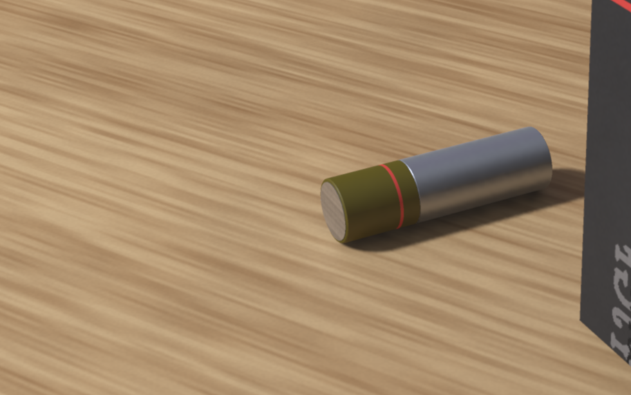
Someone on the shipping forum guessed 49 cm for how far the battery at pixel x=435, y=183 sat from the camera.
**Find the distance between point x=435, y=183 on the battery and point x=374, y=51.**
around 9.2 cm

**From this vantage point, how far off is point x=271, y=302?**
around 34.9 cm

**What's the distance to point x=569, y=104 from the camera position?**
around 41.8 cm

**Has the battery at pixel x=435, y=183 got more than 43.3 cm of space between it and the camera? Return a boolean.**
false

